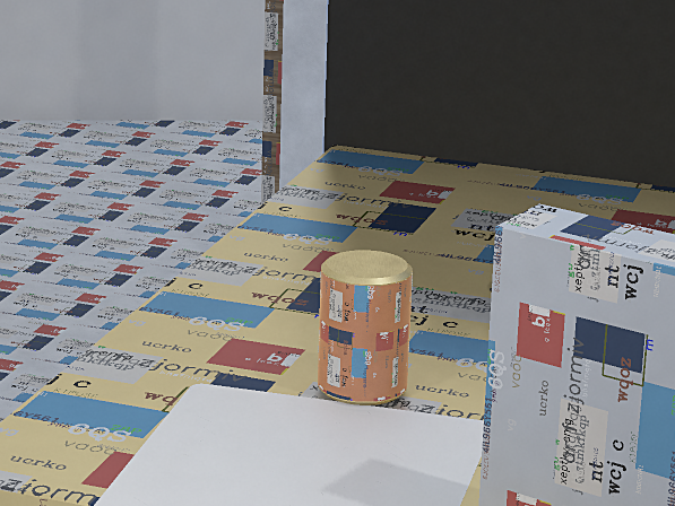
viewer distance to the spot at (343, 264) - 1.6 m.
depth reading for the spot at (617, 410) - 1.3 m.
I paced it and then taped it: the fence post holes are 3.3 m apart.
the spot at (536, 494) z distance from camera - 1.4 m.
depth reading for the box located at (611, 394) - 1.3 m.
